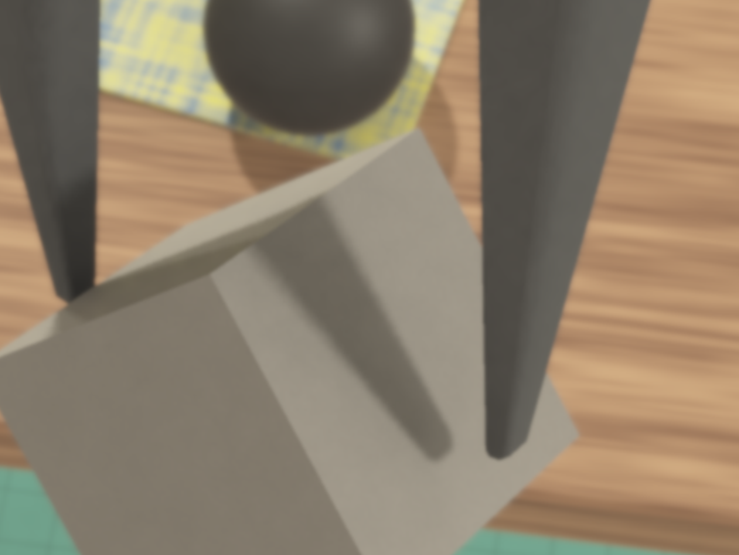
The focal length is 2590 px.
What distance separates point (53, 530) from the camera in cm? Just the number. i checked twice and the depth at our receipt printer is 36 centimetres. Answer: 146.8
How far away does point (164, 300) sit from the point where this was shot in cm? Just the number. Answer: 33.5
